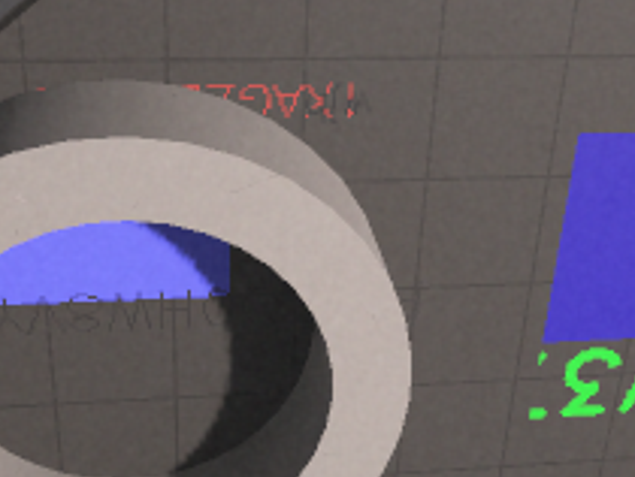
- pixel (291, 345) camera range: 0.255 m
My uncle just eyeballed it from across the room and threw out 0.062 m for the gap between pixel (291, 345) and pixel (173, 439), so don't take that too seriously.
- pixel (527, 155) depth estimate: 0.241 m
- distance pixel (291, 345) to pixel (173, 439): 0.033 m
